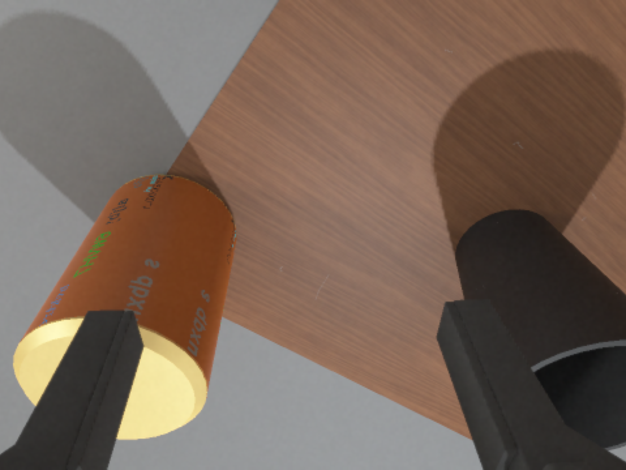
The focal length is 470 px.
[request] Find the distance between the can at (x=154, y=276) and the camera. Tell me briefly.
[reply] The camera is 18.2 centimeters from the can at (x=154, y=276).
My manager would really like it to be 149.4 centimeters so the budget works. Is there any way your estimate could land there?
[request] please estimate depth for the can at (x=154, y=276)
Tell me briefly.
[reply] About 18.2 centimeters.
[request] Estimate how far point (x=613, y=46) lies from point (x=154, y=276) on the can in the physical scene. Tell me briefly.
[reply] Looks like 22.2 centimeters.
